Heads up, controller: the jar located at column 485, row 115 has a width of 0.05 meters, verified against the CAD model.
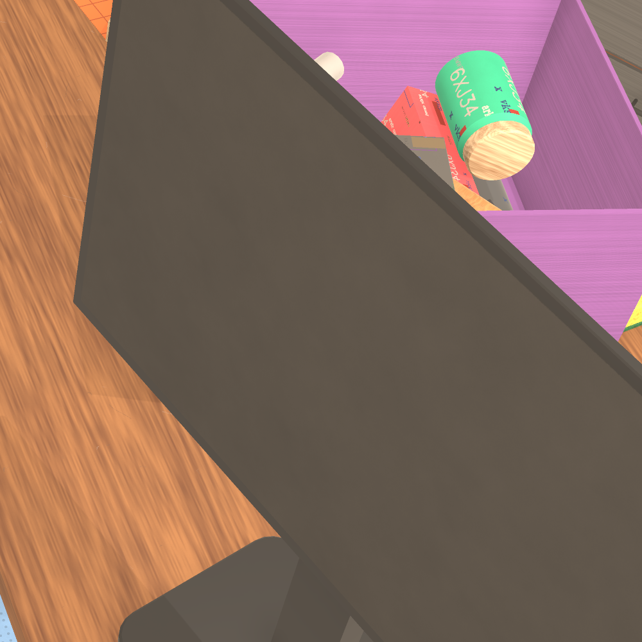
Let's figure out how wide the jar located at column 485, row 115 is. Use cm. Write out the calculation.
True span = 5.0 cm, as given
No estimate is needed, so the answer is 5.0 cm.
